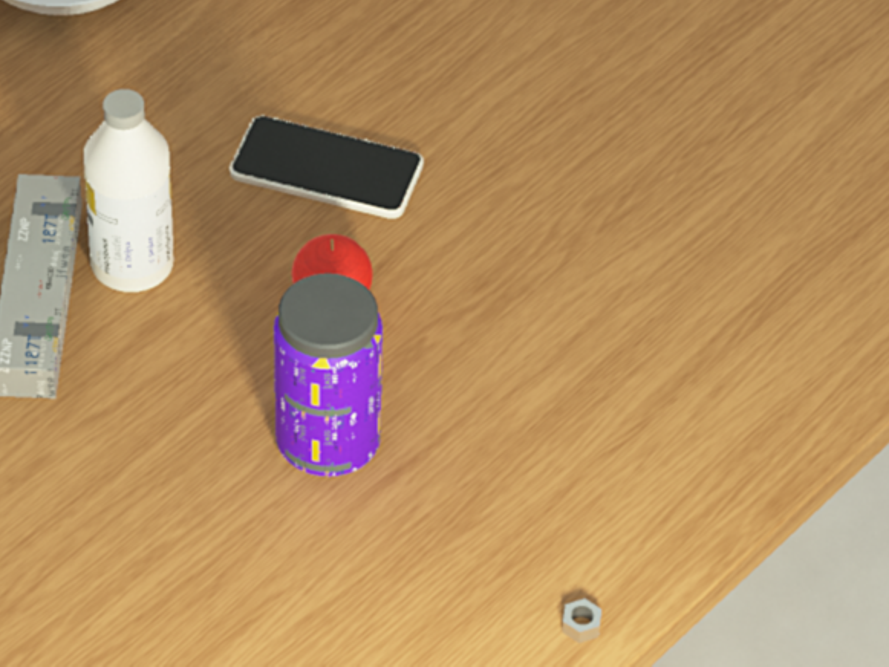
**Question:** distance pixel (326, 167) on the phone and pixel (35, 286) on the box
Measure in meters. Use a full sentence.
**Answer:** Taking depth into account, pixel (326, 167) on the phone and pixel (35, 286) on the box are 0.27 meters apart.

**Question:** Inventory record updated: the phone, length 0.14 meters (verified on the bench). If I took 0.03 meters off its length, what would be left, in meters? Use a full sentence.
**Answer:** It works out to 0.11 meters.

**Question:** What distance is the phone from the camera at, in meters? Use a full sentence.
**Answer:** Seen from the camera, the phone lies at a depth of 3.02 meters.

